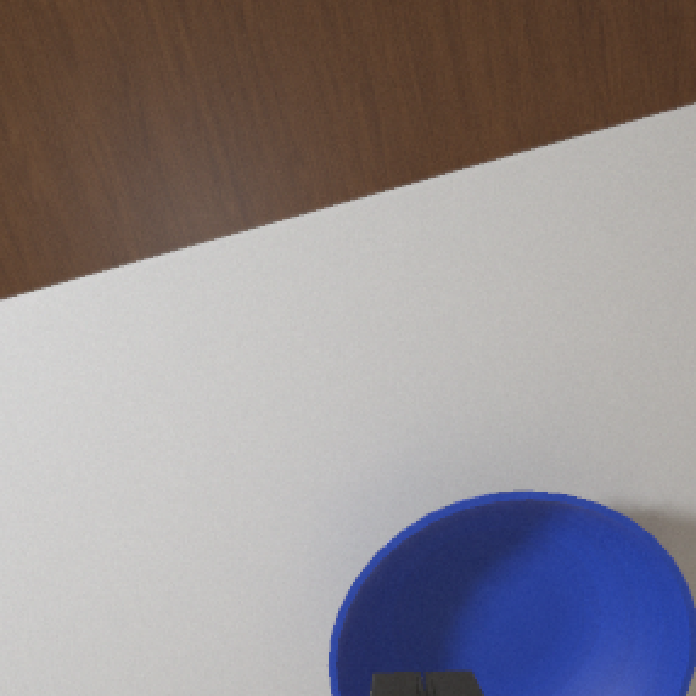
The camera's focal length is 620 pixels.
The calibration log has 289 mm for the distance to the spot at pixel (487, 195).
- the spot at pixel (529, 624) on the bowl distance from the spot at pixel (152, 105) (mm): 1329
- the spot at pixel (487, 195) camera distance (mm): 289
